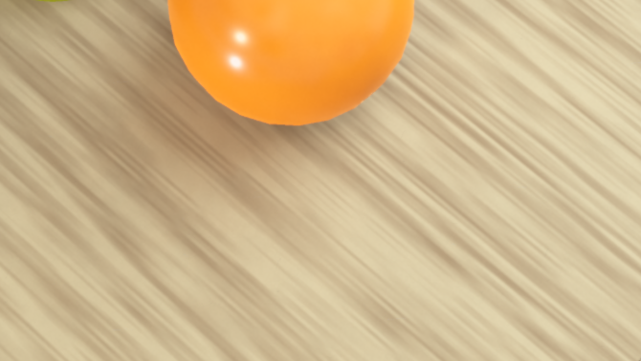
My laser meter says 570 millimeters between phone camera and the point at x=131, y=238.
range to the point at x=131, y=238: 570 millimeters
